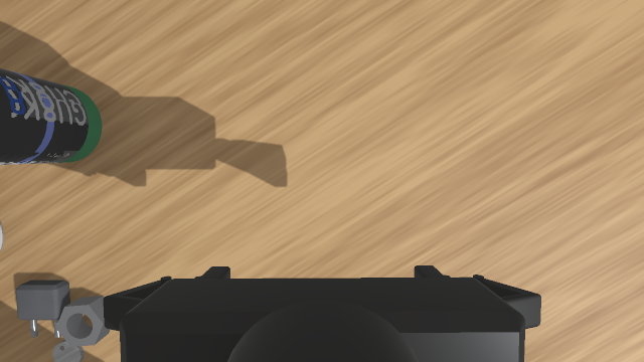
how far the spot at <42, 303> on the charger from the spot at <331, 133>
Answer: ~25.6 cm.
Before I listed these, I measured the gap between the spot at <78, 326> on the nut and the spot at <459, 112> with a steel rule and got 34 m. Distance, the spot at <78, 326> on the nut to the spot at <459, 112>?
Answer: About 34.2 cm, going by the photo. Is 34 m a typo?
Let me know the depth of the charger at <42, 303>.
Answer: ~25.7 cm.
